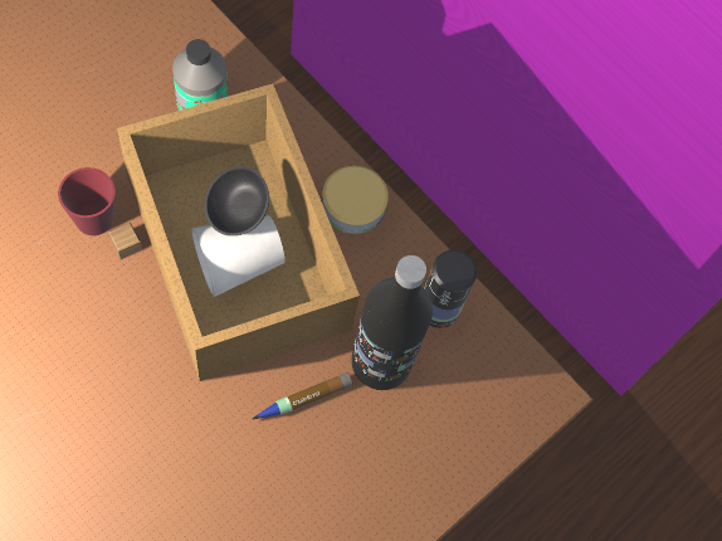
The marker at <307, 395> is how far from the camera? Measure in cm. 142.8
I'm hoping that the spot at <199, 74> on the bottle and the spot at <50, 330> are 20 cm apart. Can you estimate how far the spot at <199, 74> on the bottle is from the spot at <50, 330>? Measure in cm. 36.6
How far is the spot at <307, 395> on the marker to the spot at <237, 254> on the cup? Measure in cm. 19
